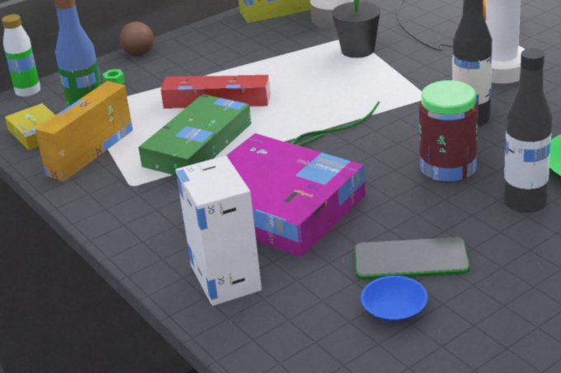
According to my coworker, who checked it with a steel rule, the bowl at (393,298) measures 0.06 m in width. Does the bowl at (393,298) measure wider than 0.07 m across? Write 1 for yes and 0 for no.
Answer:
0
